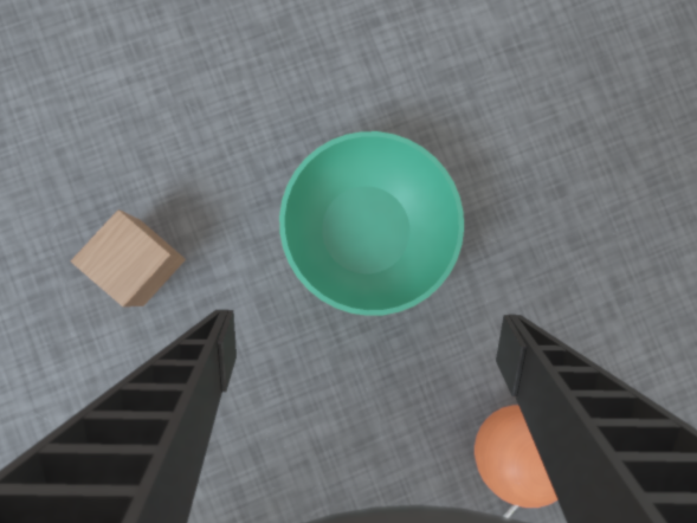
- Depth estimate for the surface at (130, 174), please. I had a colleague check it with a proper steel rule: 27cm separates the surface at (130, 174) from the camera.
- 27cm.
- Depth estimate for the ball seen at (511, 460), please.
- 23.4cm.
